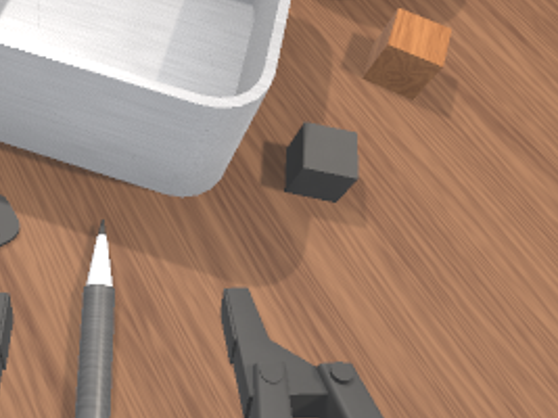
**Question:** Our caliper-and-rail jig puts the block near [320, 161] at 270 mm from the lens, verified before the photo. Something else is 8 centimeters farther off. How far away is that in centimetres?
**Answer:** 35 centimeters.

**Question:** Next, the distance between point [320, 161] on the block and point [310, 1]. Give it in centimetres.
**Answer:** 12.7 centimeters.

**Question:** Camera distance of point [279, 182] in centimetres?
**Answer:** 28.8 centimeters.

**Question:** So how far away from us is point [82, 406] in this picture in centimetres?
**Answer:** 20.7 centimeters.

